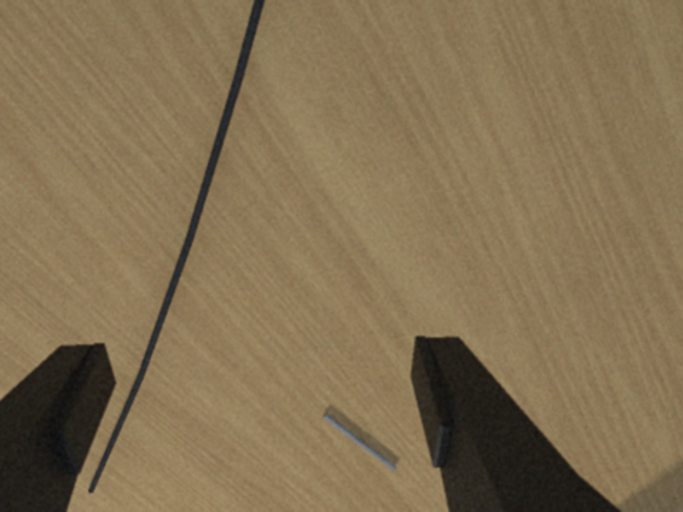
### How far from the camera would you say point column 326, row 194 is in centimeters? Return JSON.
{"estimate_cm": 20.9}

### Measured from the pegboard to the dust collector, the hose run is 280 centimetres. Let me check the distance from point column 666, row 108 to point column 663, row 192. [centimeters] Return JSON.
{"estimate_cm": 3.5}

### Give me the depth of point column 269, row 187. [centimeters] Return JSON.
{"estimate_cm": 20.6}

